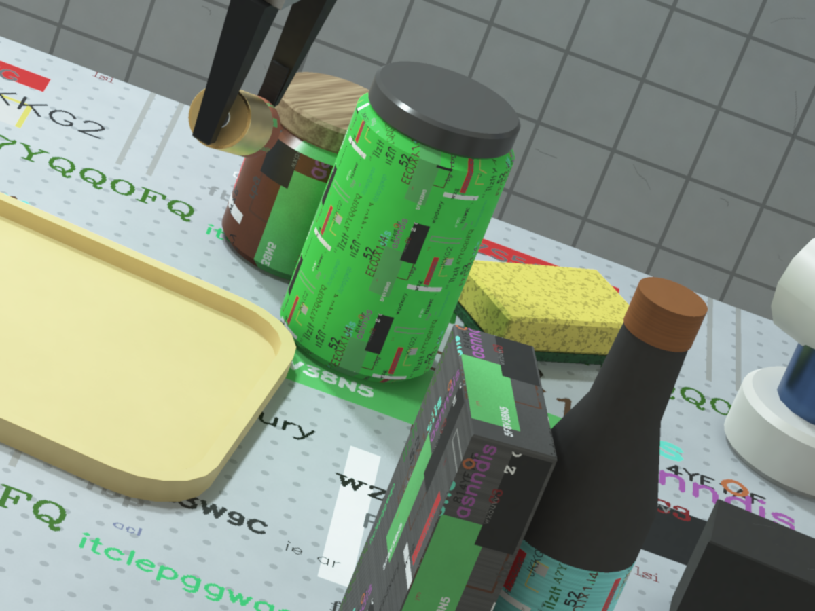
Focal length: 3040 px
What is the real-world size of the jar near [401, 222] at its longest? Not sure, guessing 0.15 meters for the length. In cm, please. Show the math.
Depth: about 158.3 cm
Edges: (340, 371), (459, 73)
Apparent size = sqrt((459 - 340)^2 + (371 - 73)^2) = 321 px
Real size = depth * apparent size / focal length = 158.3 * 321 / 3040 = 16.7 cm
